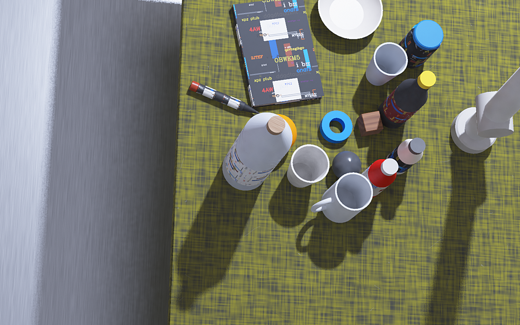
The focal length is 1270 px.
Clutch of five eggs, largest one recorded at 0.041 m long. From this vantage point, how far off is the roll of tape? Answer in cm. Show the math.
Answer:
Actual size ~ 6.7 cm
Endpoints: (324, 138), (347, 115)
Size in the image = sqrt((347 - 324)**2 + (138 - 115)**2) = 33 px
Distance from the camera = focal length * actual size / size in the image = 1270 * 6.7 / 33 = 257.8 cm
